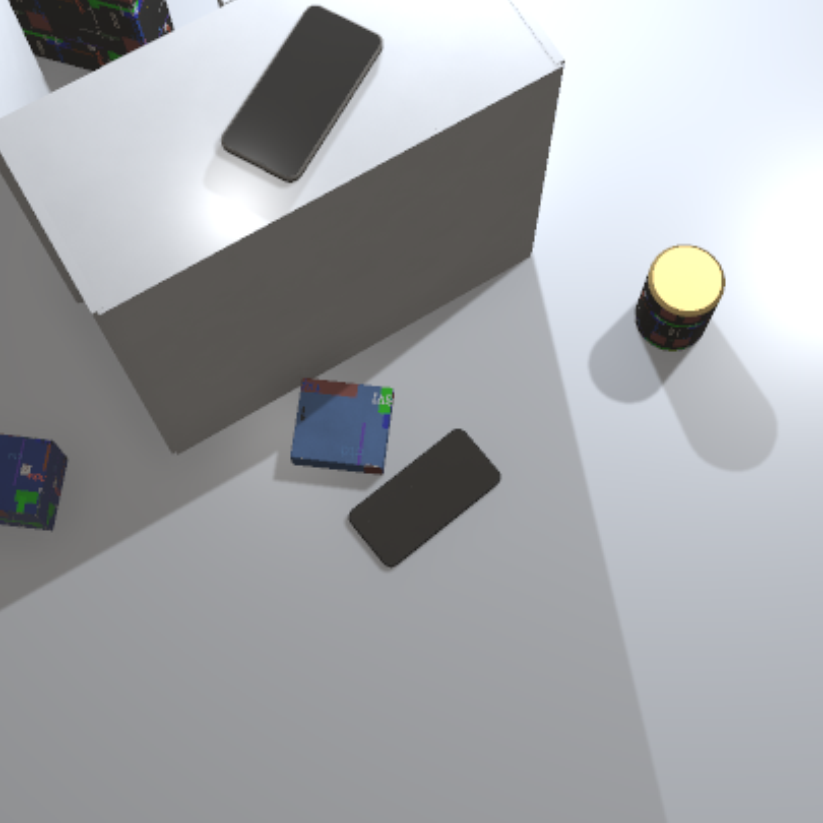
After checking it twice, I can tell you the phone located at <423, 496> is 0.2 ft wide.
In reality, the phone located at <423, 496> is 0.2 ft wide.
